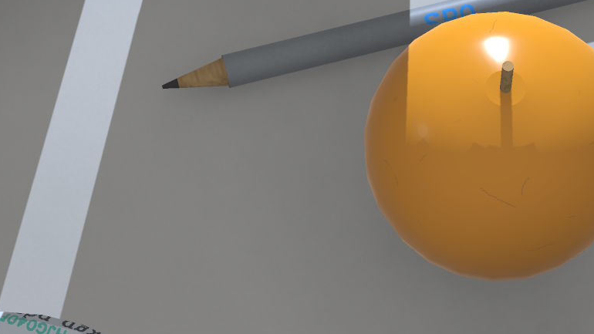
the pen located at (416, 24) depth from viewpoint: 52.5 cm
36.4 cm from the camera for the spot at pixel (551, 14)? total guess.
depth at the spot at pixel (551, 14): 53.4 cm
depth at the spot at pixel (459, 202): 46.1 cm
